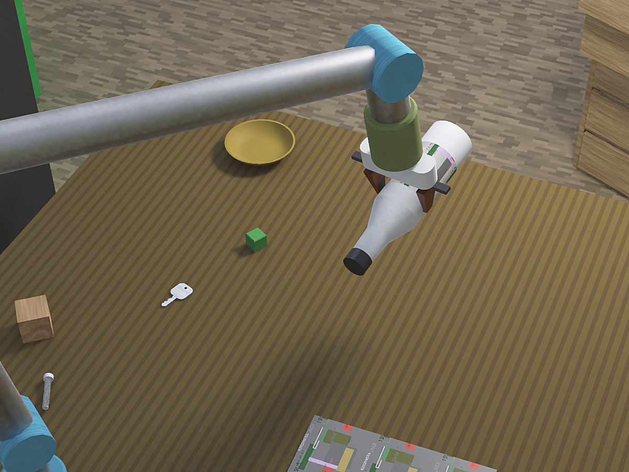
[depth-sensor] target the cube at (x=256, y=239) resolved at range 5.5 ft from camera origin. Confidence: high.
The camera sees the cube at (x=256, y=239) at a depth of 5.5 ft.
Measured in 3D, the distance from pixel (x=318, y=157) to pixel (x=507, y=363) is 1.6 ft.
